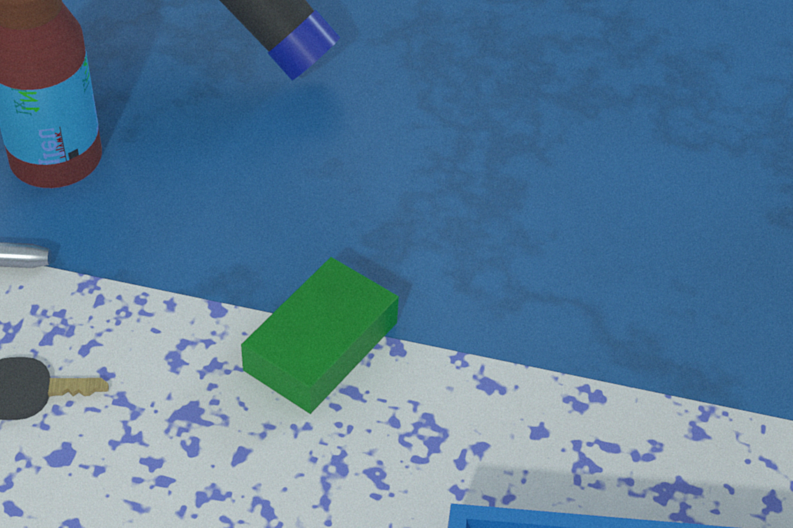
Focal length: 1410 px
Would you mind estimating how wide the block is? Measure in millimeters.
38

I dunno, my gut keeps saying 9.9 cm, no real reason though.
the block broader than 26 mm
Yes

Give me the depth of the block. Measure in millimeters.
544

